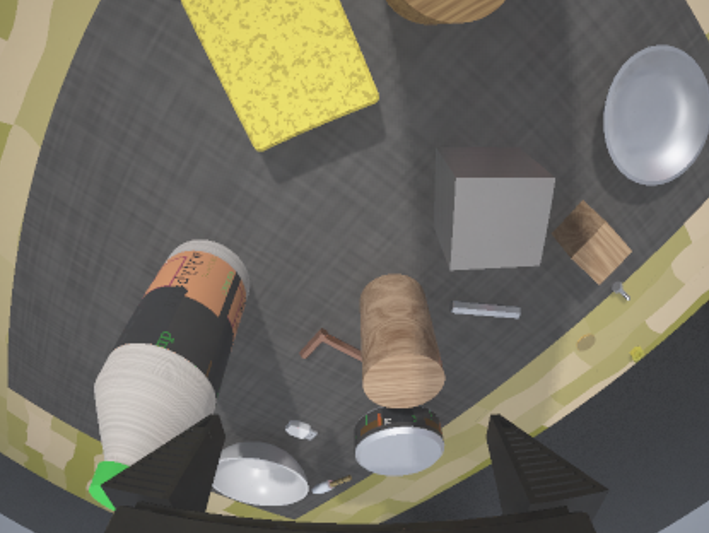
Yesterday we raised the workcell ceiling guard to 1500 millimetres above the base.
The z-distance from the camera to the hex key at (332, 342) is 314 millimetres.
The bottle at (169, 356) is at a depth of 185 millimetres.
